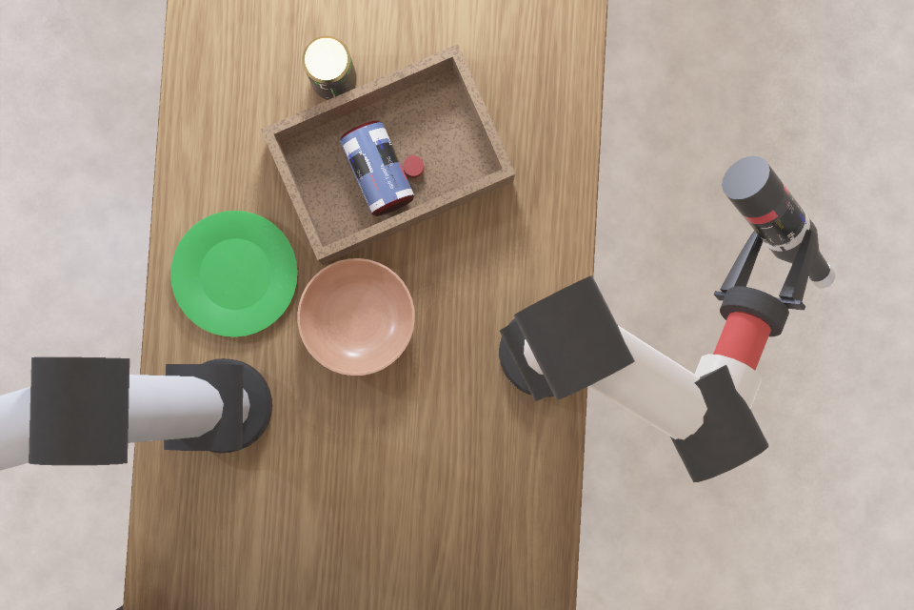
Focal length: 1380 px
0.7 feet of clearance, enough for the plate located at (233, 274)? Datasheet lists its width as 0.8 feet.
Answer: No
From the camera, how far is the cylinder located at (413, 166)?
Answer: 8.8 feet
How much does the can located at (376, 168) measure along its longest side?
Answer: 0.6 feet
